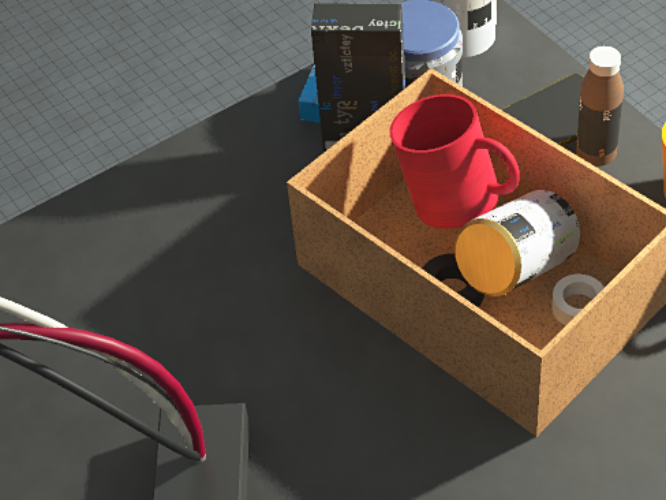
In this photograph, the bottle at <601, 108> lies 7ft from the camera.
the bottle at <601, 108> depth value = 7ft
